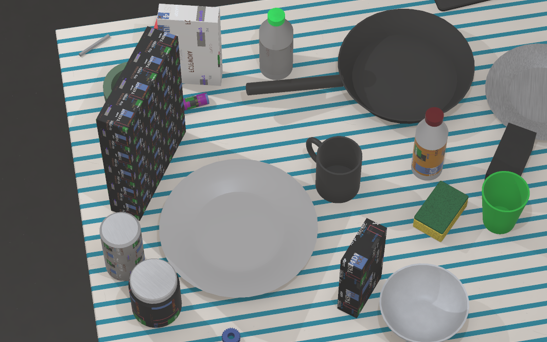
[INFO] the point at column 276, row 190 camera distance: 2.83 metres
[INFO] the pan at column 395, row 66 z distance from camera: 2.97 metres
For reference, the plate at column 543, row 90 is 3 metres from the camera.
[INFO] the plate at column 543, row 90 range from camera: 3 metres
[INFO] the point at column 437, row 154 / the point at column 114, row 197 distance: 0.55 metres
